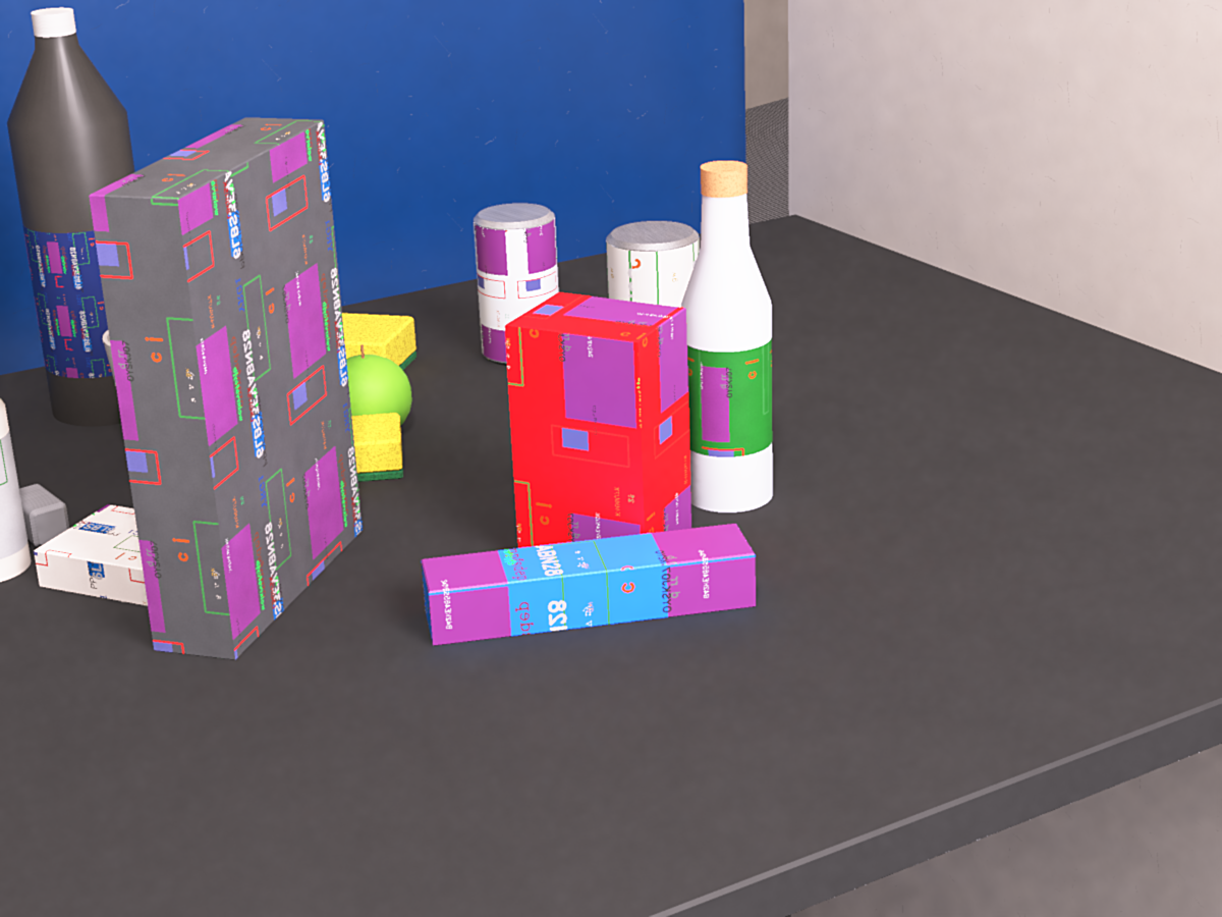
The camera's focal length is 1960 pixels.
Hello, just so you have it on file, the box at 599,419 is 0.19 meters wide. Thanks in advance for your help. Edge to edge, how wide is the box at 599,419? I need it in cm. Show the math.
Physical span = 19.0 cm (your figure)
So the width is 19.0 cm.
